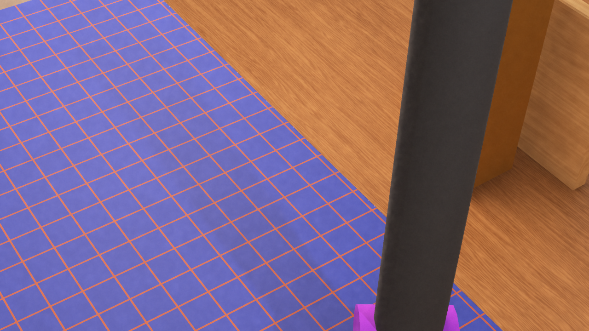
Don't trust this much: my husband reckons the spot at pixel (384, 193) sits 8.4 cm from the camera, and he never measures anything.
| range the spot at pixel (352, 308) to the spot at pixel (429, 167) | 43.1 cm |
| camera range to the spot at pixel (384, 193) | 252.7 cm |
